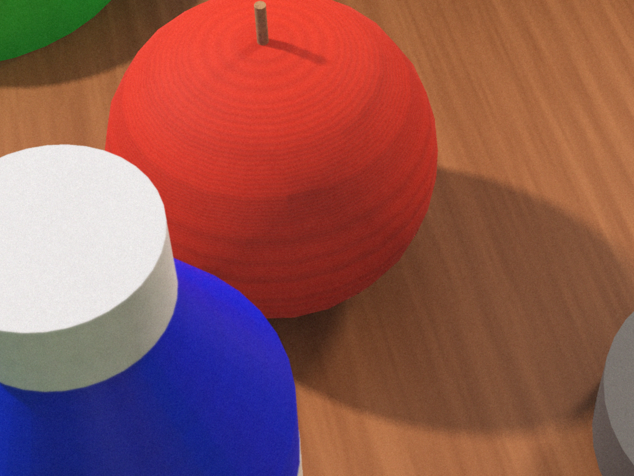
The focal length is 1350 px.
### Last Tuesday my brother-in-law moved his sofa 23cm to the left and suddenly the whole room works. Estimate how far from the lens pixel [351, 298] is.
I'd estimate 33.2cm.

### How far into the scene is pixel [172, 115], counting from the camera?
It's 28.3cm away.

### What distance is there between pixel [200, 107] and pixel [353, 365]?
7.6cm or so.

